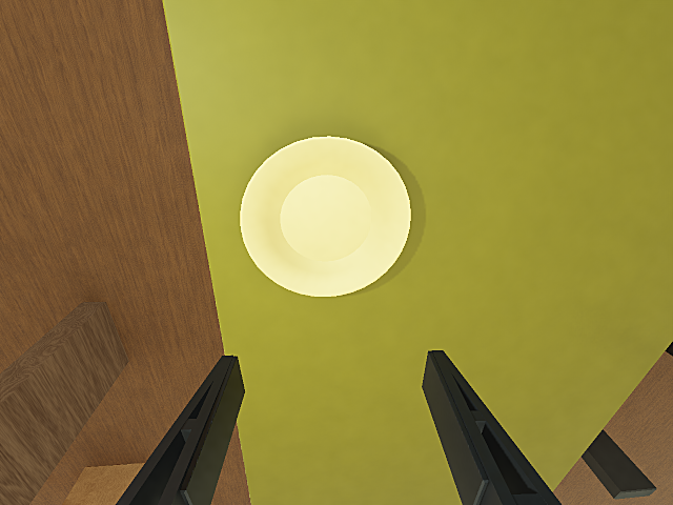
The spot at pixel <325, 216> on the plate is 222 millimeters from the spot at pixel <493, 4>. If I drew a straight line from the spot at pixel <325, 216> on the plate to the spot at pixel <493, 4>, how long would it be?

222 millimeters

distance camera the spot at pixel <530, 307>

384 millimeters

